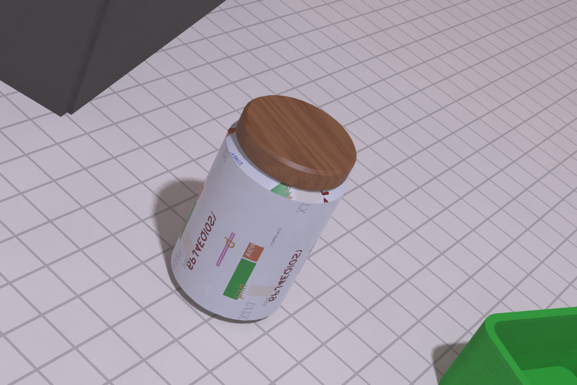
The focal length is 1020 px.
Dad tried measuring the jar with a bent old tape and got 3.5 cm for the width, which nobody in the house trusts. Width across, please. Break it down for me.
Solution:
Depth ~ 59.4 cm
Edges: (205, 180), (319, 237)
Size in the image = sqrt((319 - 205)**2 + (237 - 180)**2) = 127 px
Physical size = depth * size in the image / focal length = 59.4 * 127 / 1020 = 7.4 cm
